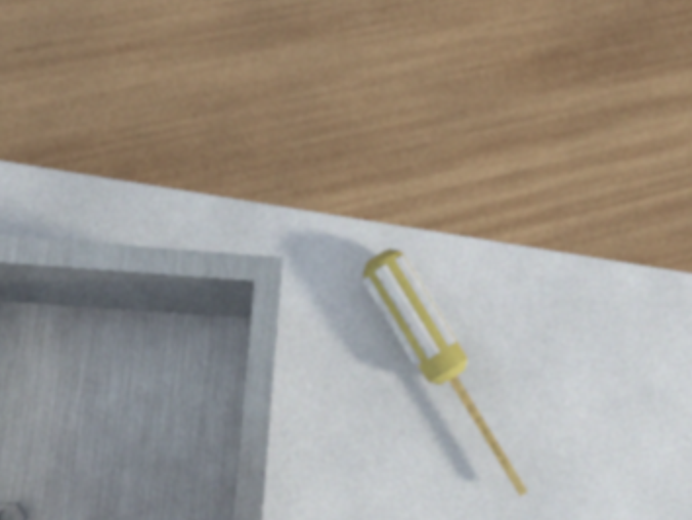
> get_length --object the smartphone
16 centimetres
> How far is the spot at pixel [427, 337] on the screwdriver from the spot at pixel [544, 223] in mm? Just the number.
70
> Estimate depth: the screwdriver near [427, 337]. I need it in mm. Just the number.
272
